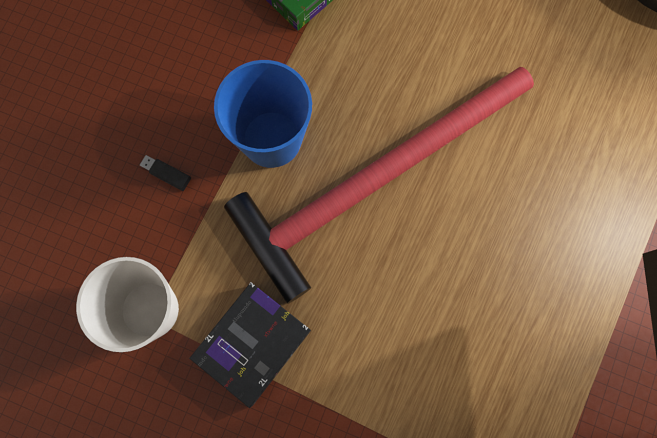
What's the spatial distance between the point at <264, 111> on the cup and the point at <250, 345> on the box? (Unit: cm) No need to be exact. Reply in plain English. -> It's about 23 centimetres.
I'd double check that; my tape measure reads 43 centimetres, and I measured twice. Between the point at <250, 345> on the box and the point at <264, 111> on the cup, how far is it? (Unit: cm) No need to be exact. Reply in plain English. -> Straight line: 43 centimetres.
